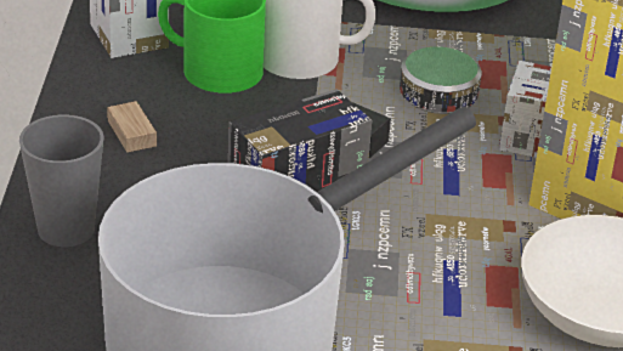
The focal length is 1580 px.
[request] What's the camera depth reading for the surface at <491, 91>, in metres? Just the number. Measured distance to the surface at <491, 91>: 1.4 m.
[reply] 1.4
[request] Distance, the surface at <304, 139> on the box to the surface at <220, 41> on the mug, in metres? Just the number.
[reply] 0.17
